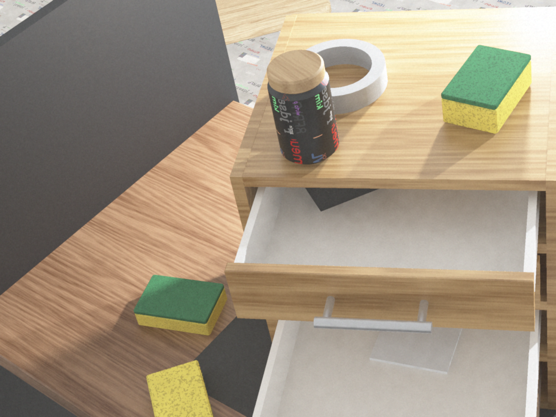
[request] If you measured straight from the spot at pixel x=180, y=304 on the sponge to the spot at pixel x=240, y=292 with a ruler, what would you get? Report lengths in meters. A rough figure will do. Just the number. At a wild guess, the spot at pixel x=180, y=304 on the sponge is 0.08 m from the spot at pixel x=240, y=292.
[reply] 0.4
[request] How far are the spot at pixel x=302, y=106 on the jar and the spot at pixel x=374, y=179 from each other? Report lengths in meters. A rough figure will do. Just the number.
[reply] 0.1
